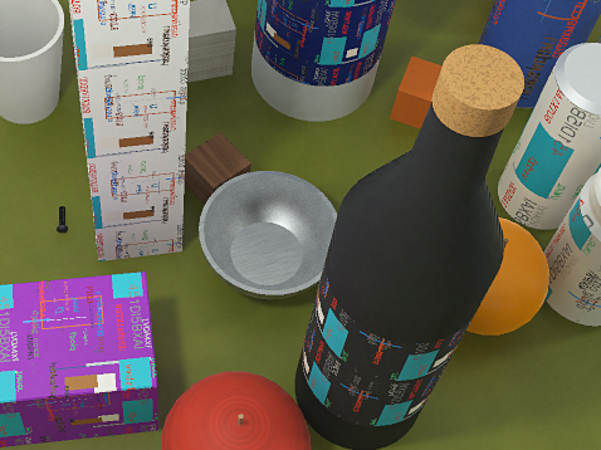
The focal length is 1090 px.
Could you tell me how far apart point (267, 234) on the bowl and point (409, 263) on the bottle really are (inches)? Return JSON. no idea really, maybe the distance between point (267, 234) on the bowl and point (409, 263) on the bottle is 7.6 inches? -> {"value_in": 9.6}
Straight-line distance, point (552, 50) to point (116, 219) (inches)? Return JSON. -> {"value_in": 12}
